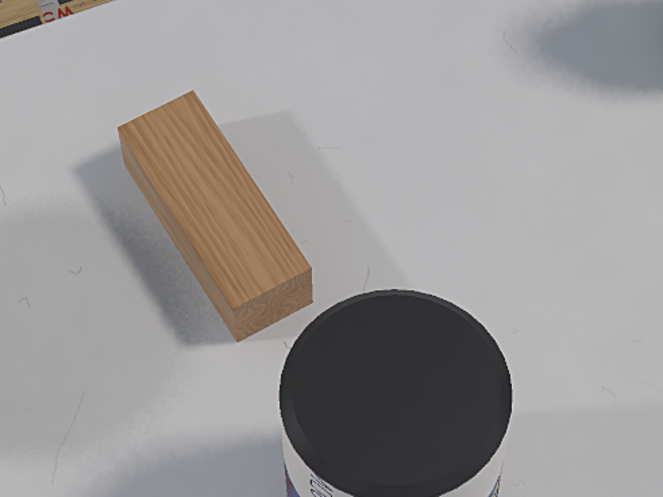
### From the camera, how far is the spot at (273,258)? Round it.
Approx. 76 centimetres.

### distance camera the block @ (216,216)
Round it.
Approx. 76 centimetres.

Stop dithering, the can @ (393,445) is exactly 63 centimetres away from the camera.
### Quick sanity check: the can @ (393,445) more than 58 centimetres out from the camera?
Yes.

